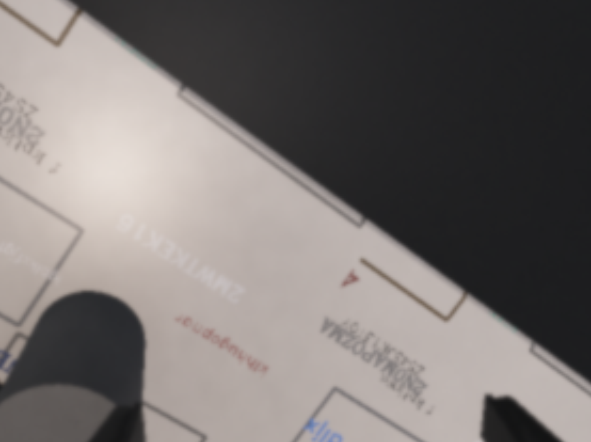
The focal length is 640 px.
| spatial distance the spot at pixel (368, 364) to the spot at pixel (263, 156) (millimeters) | 98 |
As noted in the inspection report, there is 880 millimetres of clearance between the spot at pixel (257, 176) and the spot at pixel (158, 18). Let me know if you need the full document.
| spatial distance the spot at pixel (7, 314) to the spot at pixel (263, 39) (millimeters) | 913 |
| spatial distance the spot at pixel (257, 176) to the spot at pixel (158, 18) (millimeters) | 880 |
